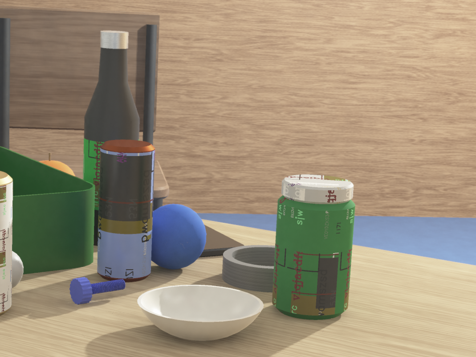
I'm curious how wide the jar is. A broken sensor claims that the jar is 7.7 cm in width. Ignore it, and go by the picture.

6.9 cm

